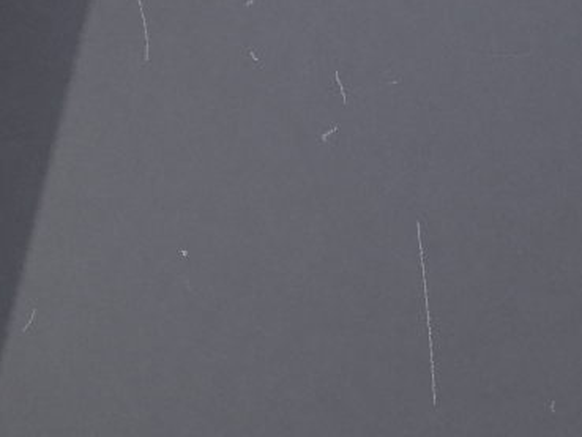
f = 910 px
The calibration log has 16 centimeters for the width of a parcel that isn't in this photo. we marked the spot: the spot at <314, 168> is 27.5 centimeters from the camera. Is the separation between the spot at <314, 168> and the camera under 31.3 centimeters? Yes
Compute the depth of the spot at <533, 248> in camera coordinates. The depth is 29.2 centimeters.
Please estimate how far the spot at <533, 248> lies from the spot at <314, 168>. I get 7.4 centimeters.
